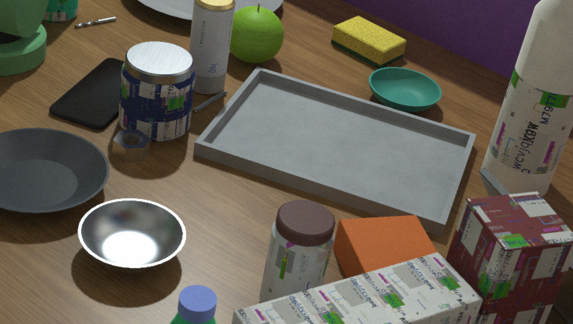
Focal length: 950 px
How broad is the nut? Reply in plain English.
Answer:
Just about 4.2 centimeters.
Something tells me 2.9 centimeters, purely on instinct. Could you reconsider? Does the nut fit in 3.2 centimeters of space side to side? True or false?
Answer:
false
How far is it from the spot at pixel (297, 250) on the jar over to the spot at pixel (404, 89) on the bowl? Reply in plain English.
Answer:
They're about 52.9 centimeters apart.
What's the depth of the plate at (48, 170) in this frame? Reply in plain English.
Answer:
I'd estimate 108.8 centimeters.
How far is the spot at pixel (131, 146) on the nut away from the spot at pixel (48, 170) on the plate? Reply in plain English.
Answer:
About 9.9 centimeters, straight-line.
